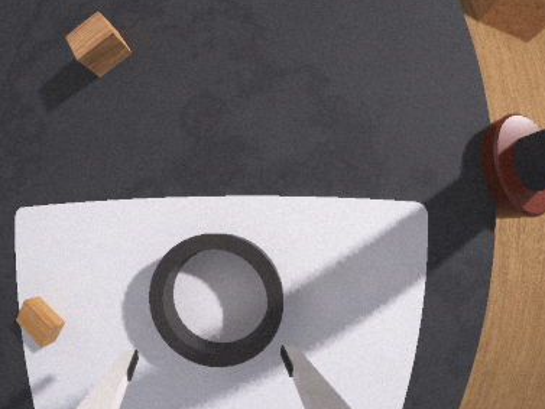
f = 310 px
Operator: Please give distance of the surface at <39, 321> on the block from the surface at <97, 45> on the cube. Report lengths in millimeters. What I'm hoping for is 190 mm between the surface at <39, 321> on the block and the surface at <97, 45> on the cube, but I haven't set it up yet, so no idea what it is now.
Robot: 255 mm
